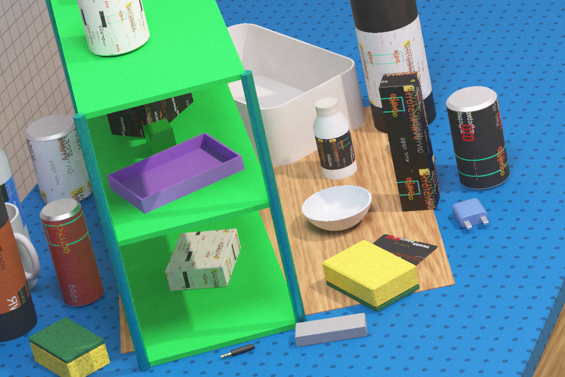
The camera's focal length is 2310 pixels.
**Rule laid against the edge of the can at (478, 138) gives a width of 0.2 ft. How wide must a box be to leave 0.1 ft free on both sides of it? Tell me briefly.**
That comes to 0.4 ft.

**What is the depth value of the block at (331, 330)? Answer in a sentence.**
The distance between the lens and the block at (331, 330) is 8.5 ft.

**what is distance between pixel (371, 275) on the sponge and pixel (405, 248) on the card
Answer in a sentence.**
The vector from pixel (371, 275) on the sponge to pixel (405, 248) on the card has a length of 0.4 ft.

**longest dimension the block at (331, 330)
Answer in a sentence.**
The span of the block at (331, 330) along its longest direction is 0.3 ft.

